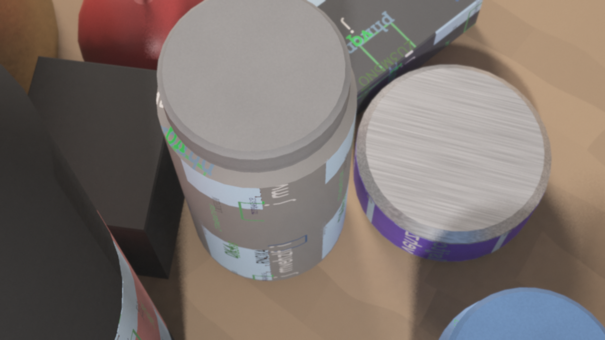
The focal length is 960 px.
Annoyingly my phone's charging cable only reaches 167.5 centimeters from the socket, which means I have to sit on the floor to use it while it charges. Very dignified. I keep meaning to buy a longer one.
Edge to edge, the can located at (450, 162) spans 8.4 centimeters.
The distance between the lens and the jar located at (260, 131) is 30.4 centimeters.
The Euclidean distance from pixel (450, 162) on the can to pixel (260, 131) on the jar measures 13.3 centimeters.
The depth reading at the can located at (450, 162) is 41.2 centimeters.
